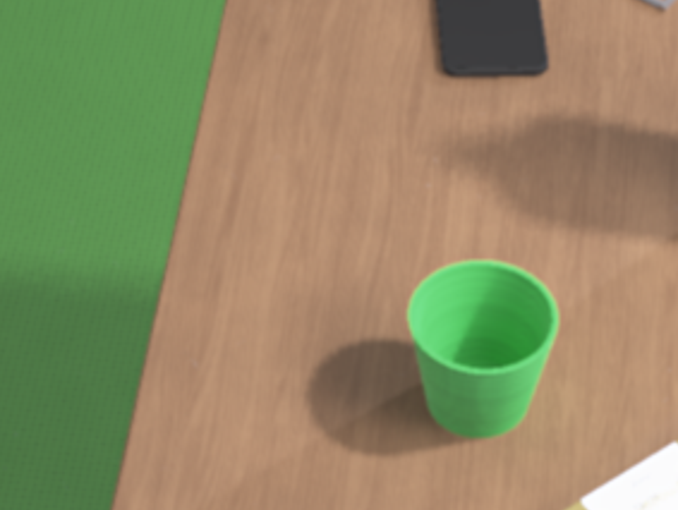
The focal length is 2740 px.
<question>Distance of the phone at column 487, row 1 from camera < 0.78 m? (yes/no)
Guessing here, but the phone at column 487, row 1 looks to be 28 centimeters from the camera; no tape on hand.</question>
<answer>No</answer>
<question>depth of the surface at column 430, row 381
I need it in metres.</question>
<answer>1.6 m</answer>
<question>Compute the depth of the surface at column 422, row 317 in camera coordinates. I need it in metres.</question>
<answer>1.61 m</answer>
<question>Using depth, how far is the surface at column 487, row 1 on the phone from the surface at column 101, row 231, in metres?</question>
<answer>1.19 m</answer>
